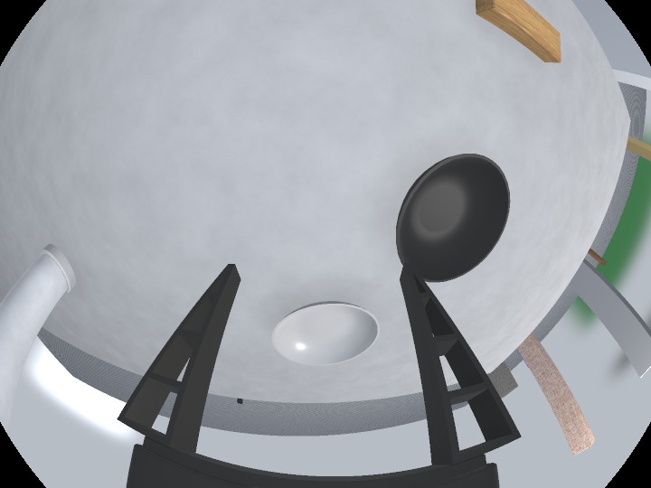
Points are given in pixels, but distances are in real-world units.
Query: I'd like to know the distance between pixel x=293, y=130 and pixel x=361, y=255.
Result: 14.5 cm
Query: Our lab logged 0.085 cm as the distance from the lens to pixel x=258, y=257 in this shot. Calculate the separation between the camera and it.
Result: Roughly 23.6 cm. The 0.085 cm figure must have the wrong number or unit.
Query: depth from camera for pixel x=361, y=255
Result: 24.9 cm
